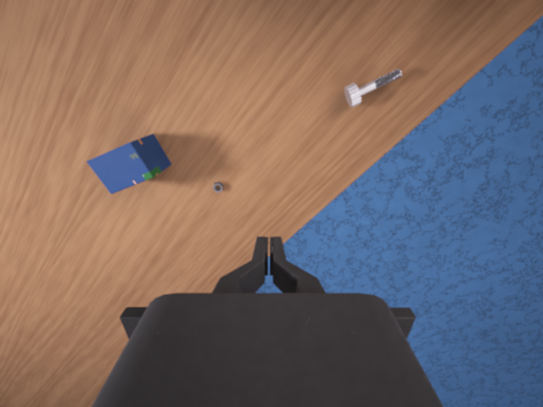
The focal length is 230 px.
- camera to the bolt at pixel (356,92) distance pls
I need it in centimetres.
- It's about 25 cm away.
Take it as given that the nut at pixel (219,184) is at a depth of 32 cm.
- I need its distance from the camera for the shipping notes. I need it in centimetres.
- Based on your figure, 32 cm.
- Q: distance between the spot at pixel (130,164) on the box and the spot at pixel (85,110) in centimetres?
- 10.4 cm
